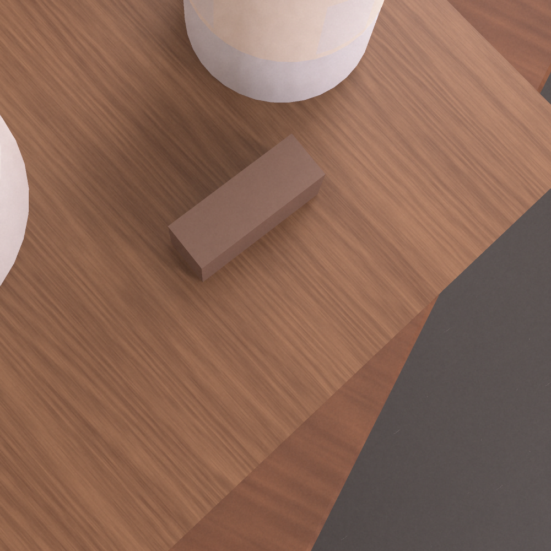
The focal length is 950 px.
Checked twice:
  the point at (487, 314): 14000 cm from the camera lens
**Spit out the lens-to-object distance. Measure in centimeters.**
About 132.4 cm, going by the photo. Is 14000 cm a typo?

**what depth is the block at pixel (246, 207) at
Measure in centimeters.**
It's roughly 34.1 cm from the lens.

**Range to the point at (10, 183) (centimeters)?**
The camera is 33.1 cm from the point at (10, 183).

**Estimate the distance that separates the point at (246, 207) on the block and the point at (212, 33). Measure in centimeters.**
approx 6.3 cm

